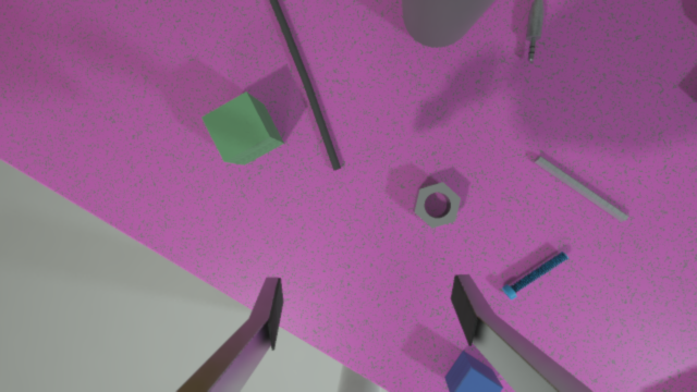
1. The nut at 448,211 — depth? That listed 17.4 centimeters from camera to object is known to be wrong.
21.7 centimeters.
